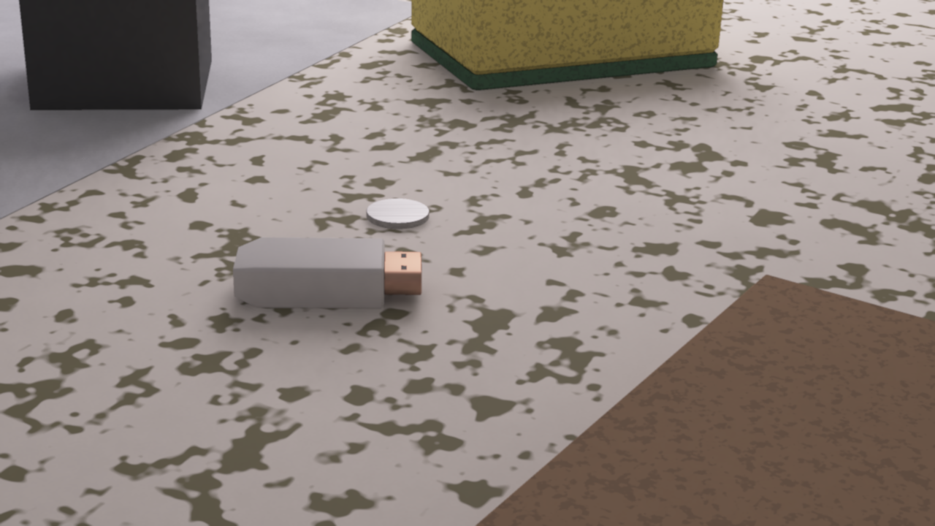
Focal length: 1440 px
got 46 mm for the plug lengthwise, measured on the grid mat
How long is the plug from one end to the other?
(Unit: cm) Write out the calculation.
Real size ≈ 4.6 cm (your figure)
Answer: 4.6 cm
